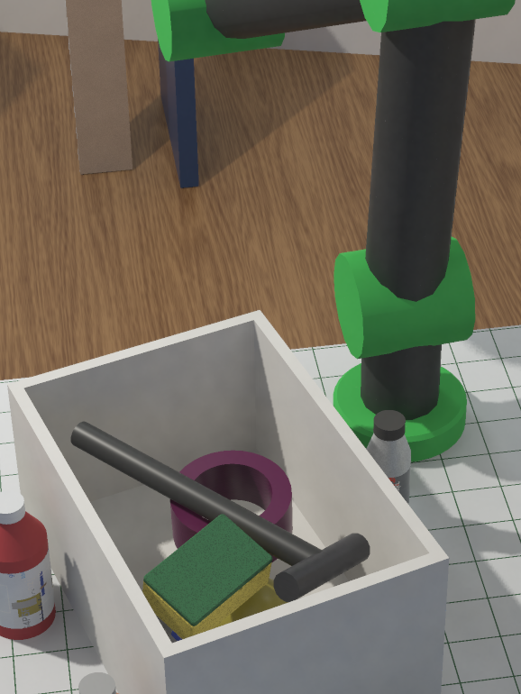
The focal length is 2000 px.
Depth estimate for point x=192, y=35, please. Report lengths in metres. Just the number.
1.94
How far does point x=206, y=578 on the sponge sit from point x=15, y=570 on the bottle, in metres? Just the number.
0.19
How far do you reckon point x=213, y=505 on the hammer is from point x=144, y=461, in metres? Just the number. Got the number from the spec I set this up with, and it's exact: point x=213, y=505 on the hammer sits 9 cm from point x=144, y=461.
0.09
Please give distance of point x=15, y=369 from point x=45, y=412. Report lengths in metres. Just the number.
1.89
